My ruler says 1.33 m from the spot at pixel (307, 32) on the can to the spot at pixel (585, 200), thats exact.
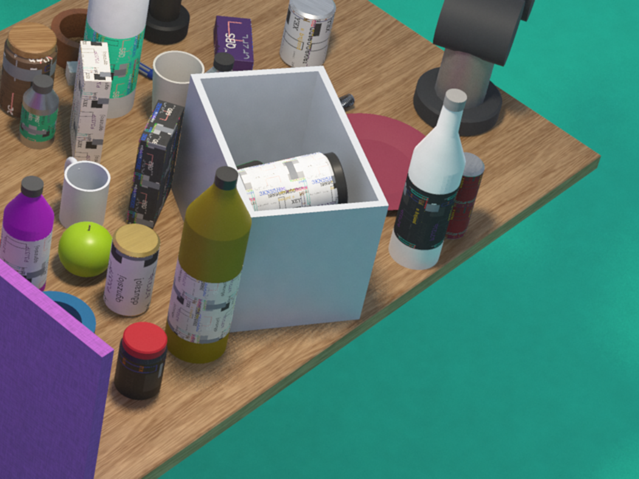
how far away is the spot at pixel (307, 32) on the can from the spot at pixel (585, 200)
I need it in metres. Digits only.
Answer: 1.33
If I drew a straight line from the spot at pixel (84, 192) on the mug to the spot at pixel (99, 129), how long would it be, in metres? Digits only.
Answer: 0.14
